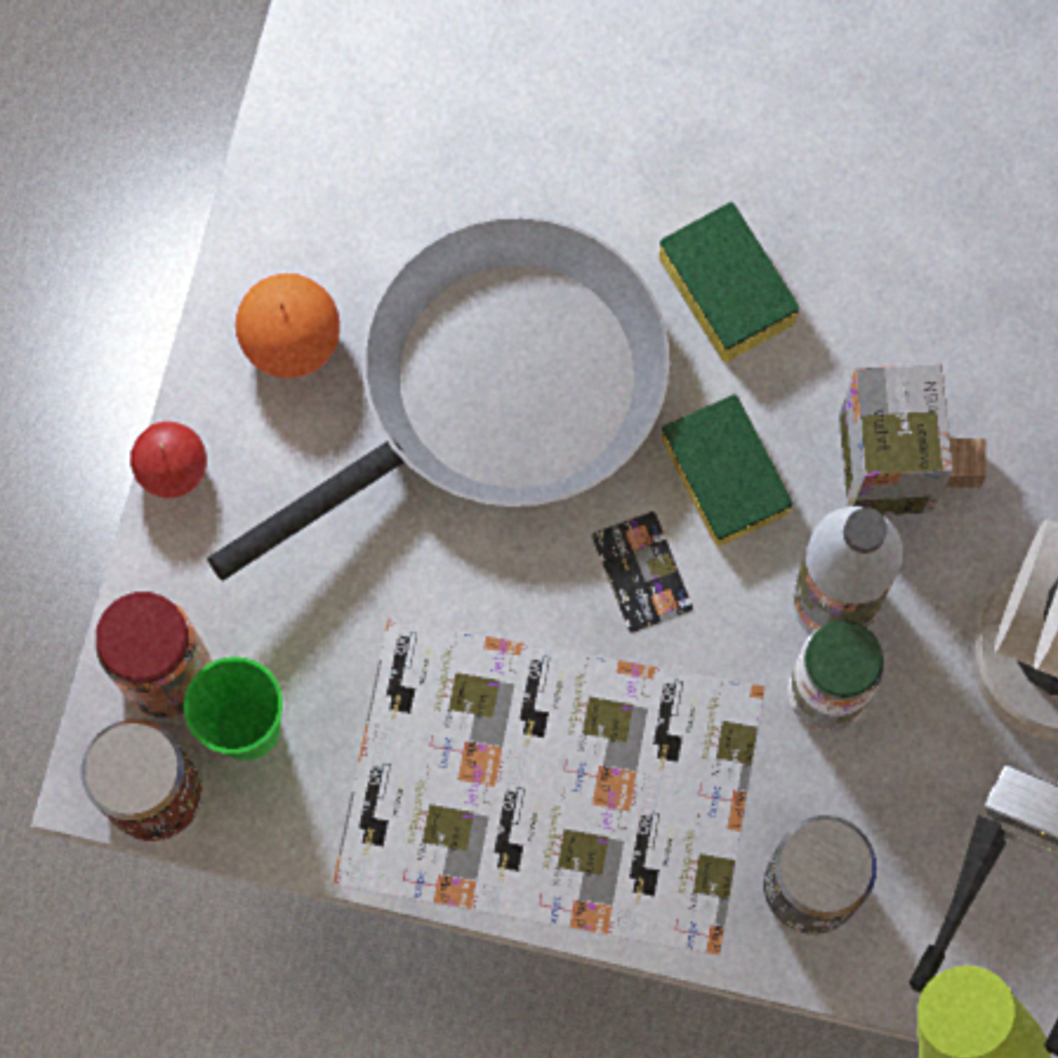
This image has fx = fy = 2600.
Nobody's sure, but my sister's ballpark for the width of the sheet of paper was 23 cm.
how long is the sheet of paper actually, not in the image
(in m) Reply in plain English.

I'd say 0.3 meters.

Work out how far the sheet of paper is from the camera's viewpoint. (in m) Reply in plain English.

The sheet of paper sits about 1.99 meters away.

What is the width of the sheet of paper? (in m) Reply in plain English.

My estimate is 0.21 meters.

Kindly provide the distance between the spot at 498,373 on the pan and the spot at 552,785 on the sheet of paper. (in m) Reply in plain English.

Somewhere around 0.33 meters.

